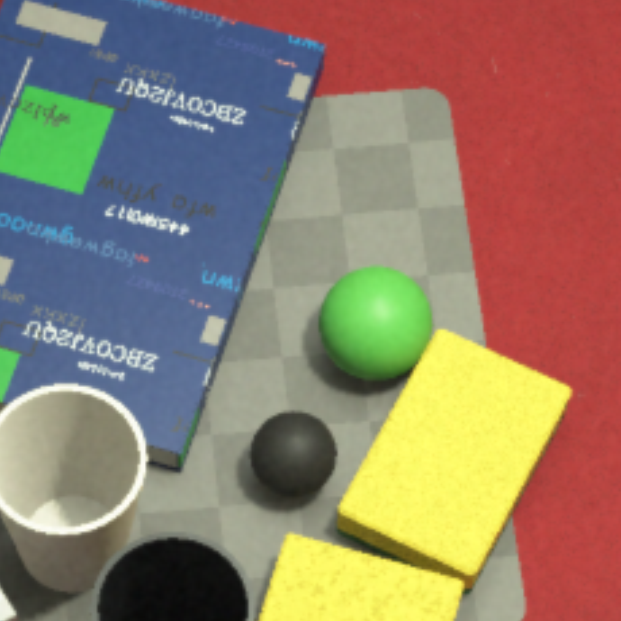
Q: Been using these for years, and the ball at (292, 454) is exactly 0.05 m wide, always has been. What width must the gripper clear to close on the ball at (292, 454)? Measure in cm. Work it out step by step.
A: Actual size ~ 5.0 cm (given)
So the width is 5.0 cm.
